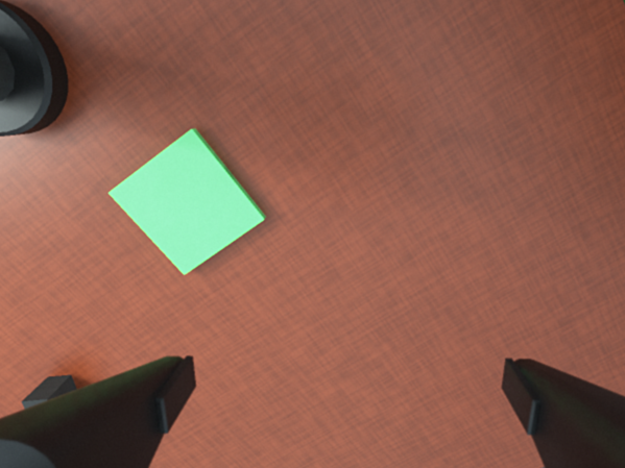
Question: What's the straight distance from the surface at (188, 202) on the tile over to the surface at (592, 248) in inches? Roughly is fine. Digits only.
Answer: 13

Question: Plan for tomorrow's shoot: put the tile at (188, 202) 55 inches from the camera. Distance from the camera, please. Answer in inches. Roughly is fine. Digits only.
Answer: 13

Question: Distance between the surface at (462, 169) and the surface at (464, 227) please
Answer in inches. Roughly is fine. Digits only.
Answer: 2

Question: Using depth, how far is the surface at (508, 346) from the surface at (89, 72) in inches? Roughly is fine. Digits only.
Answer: 16

